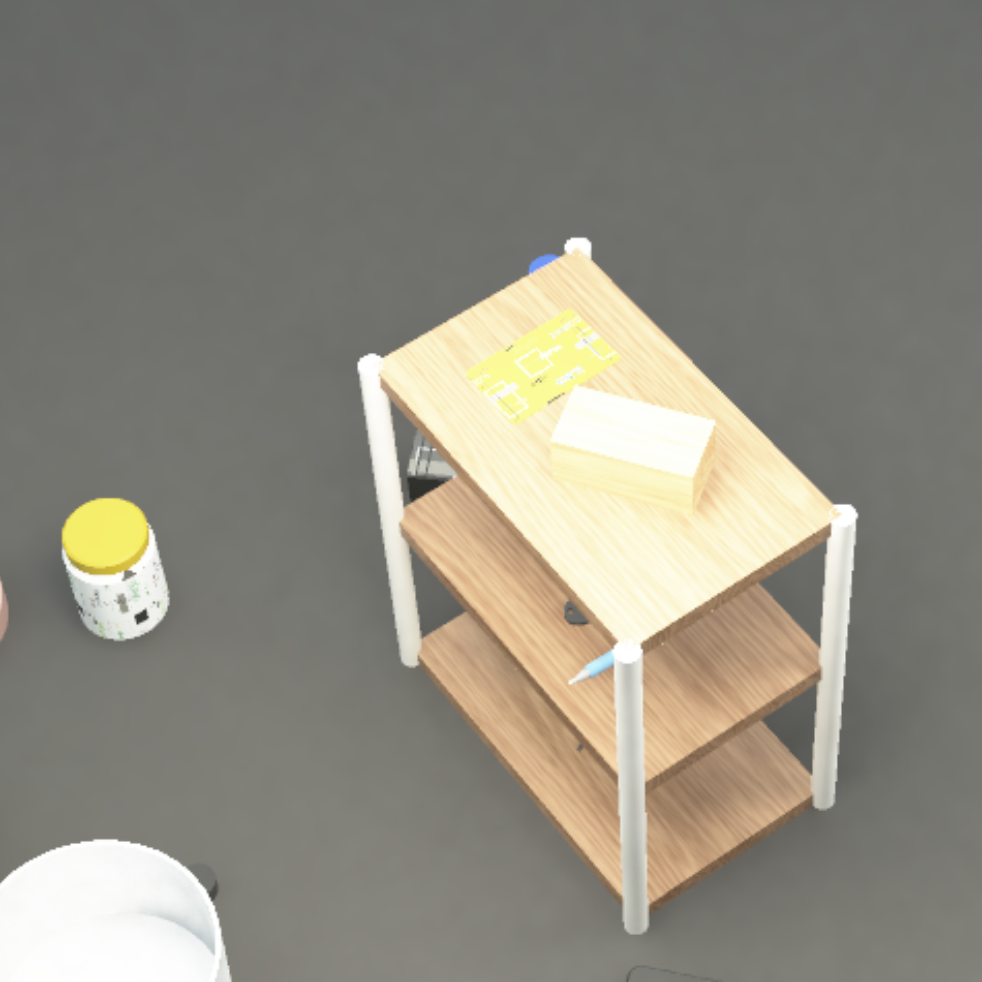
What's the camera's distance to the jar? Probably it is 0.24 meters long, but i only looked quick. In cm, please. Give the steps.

Actual size ≈ 10.7 cm
Opposite edges: (94, 500), (134, 635)
Size in the image = √((134 − 94)² + (635 − 500)²) = 141 px
Focal length ≈ 2890 px
Distance = focal length × actual size ÷ size in the image = 2890 × 10.7 ÷ 141 = 219.3 cm
